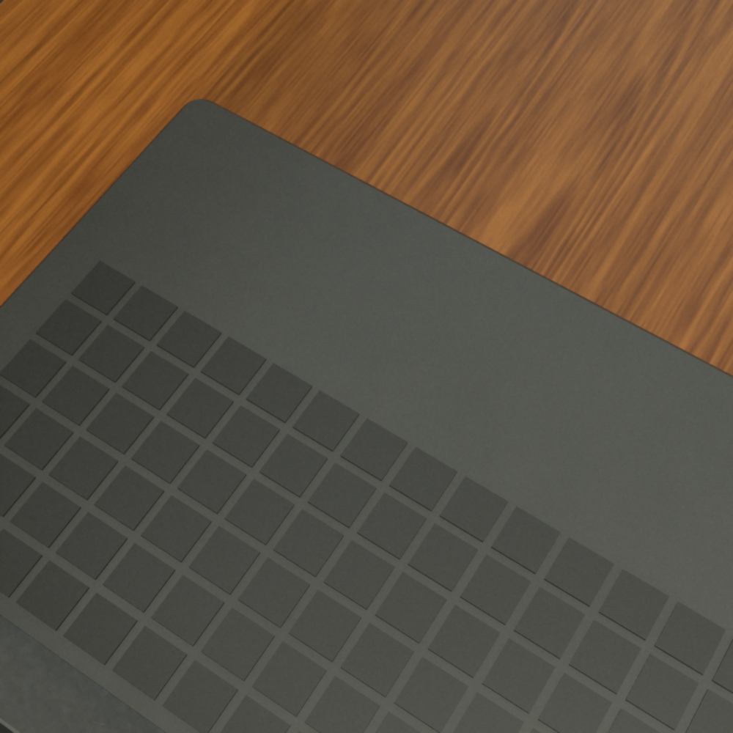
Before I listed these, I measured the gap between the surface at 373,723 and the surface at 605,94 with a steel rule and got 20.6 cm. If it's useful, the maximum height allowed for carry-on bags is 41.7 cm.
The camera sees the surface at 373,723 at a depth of 26.1 cm.
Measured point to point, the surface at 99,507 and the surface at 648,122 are 20.1 cm apart.
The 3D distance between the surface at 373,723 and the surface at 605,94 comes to 20.6 cm.
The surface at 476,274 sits 31.5 cm from the camera.
